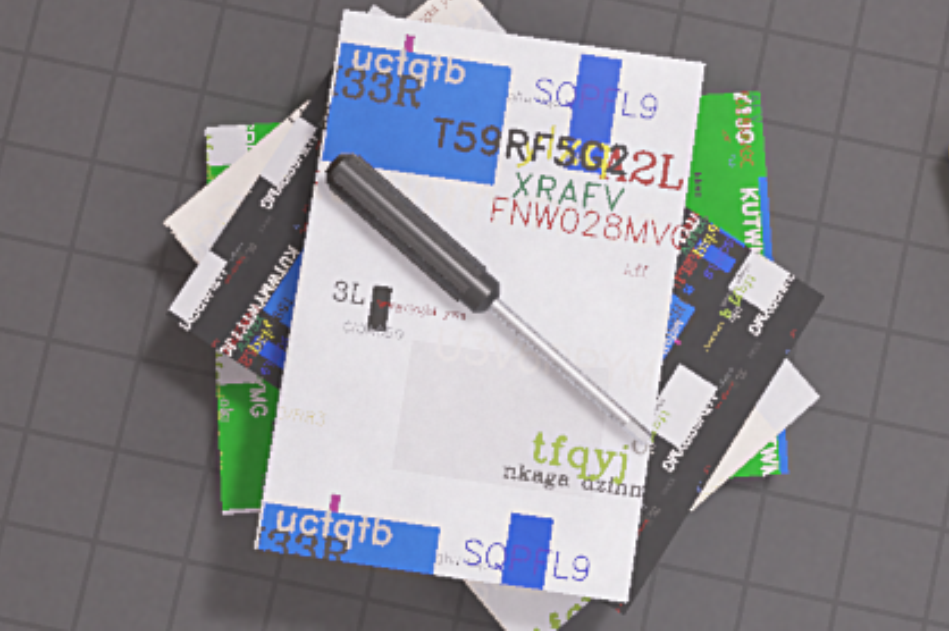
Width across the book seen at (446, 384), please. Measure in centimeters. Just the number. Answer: 13.5
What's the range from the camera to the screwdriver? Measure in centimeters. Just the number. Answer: 68.2
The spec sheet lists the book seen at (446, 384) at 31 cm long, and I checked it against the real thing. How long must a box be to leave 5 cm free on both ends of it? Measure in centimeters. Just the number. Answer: 41
